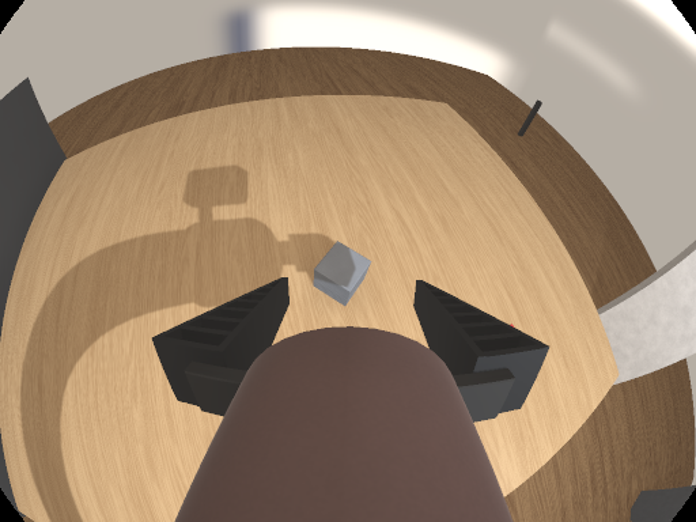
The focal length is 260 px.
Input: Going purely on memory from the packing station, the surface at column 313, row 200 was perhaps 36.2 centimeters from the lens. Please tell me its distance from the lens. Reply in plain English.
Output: Measured from the camera, the surface at column 313, row 200 is 31.3 centimeters away.
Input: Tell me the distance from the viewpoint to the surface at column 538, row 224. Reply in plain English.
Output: Along the camera's viewing axis, the surface at column 538, row 224 is 36.3 centimeters out.
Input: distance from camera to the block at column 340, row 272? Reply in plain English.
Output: Measured from the camera, the block at column 340, row 272 is 22.4 centimeters away.
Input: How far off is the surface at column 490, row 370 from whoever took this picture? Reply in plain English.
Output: The depth of the surface at column 490, row 370 is 6.5 centimeters.
